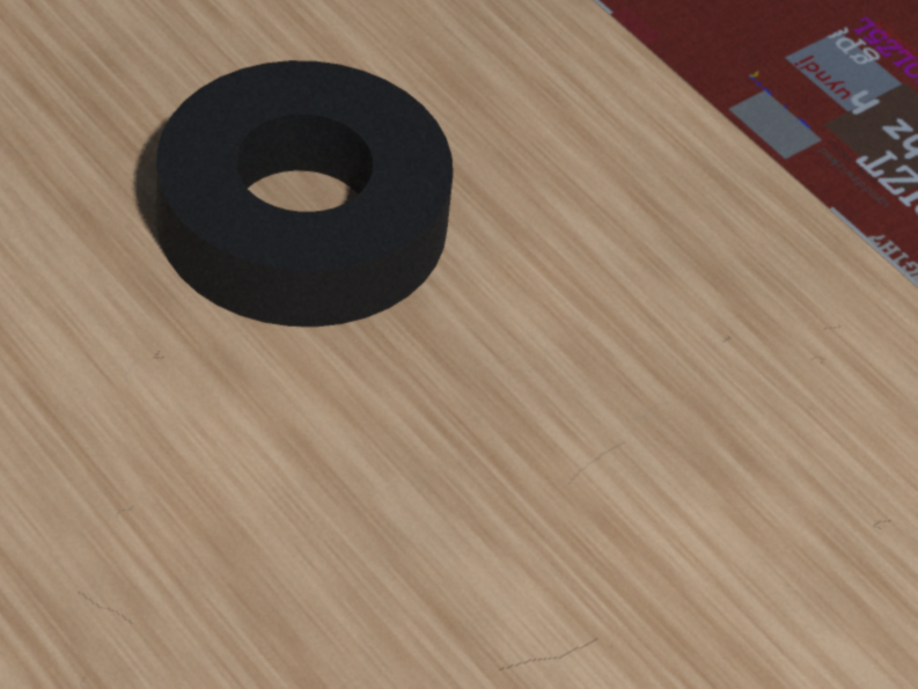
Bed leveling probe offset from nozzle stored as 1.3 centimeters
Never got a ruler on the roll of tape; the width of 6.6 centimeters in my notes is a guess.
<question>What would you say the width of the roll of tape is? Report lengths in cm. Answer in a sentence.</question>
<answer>The width of the roll of tape is 6.8 centimeters.</answer>
